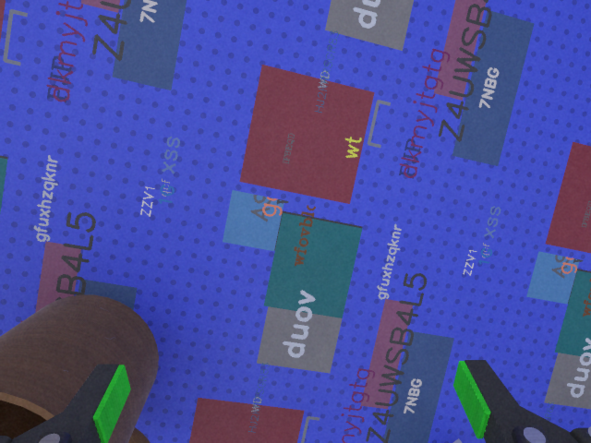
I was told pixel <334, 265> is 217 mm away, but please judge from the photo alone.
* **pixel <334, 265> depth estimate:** 273 mm
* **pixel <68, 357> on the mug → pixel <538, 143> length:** 313 mm
